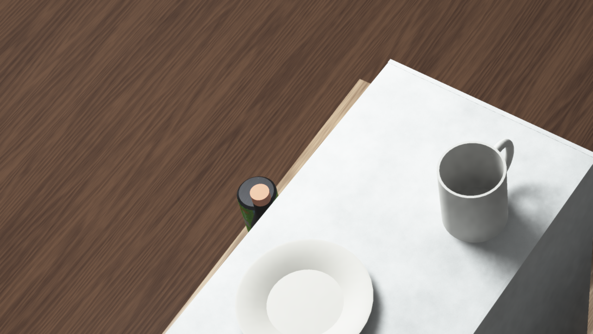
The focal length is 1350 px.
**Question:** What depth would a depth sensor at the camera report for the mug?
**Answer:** about 1.59m

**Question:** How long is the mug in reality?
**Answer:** about 0.12m

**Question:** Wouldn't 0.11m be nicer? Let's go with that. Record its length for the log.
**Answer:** about 0.12m

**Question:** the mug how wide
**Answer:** about 0.08m

